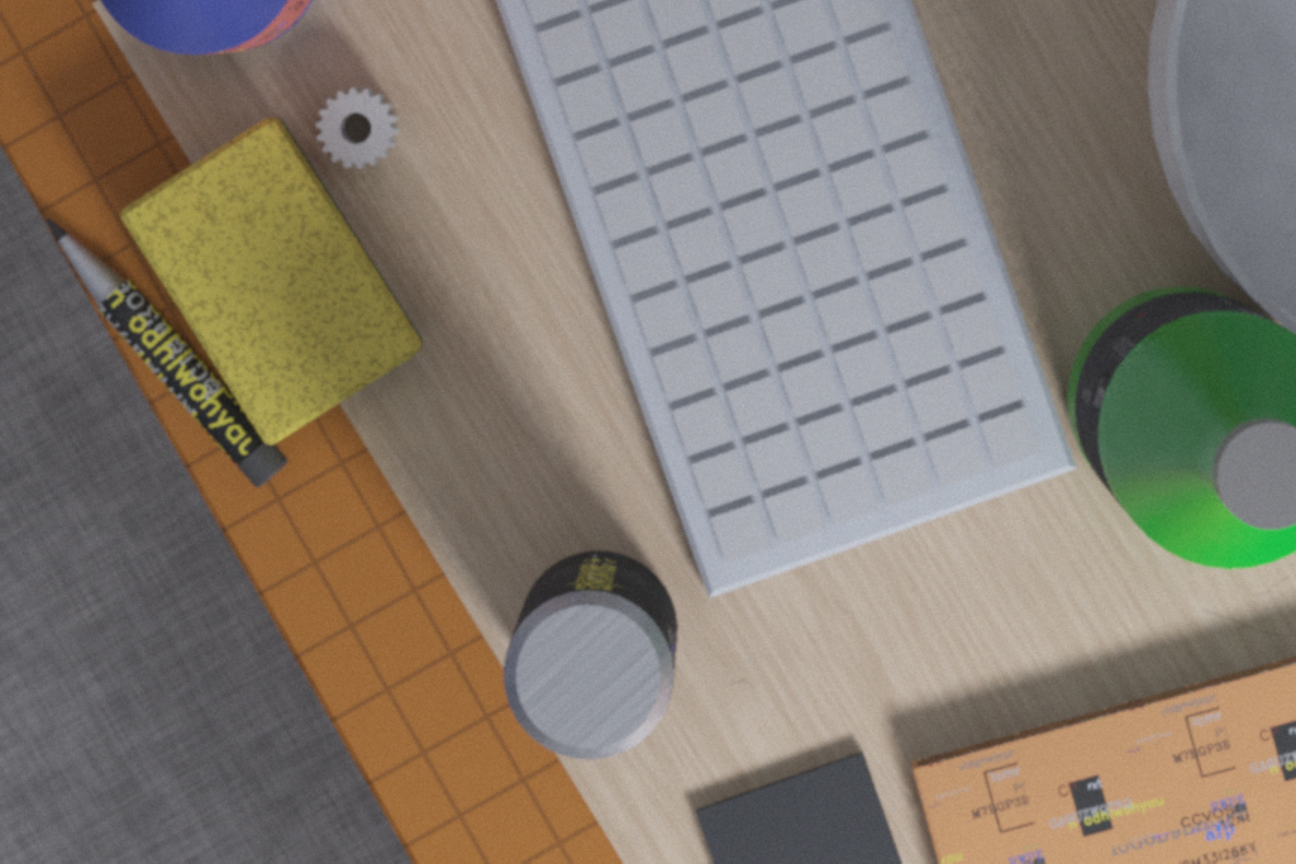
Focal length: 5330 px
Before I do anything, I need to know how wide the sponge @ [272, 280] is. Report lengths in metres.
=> 0.06m
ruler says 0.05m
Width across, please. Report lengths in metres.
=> 0.05m
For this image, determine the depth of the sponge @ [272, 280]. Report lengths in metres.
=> 1.42m
